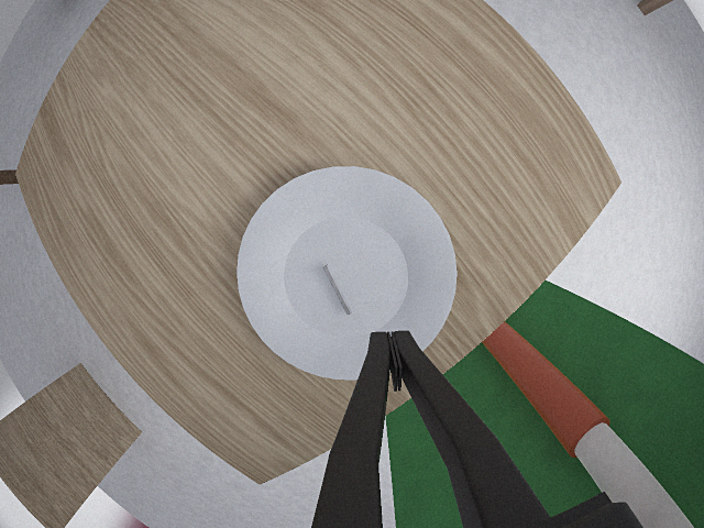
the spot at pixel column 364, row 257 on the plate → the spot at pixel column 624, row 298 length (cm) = 171.7
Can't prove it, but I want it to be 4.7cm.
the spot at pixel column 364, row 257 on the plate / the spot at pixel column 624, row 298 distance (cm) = 171.7
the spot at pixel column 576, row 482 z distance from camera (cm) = 26.4
